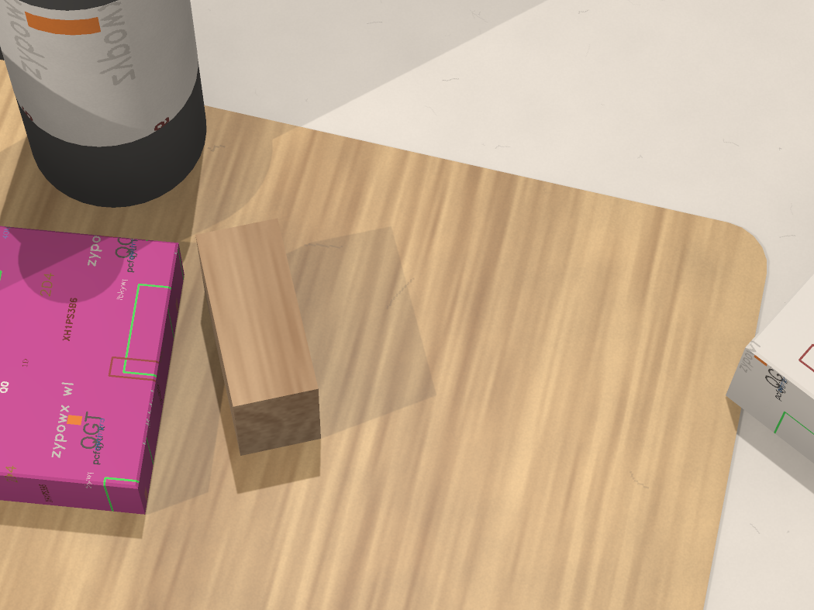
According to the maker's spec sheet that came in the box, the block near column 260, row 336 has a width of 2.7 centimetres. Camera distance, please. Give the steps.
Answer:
True span ≈ 2.7 cm (given)
Edge pixels: (216, 345), (303, 326)
Span in the image = sqrt((303 - 216)^2 + (345 - 326)^2) = 89 px
Focal length ≈ 1990 px
Distance from the camera = focal length * true span / span in the image = 1990 * 2.7 / 89 = 60.4 cm
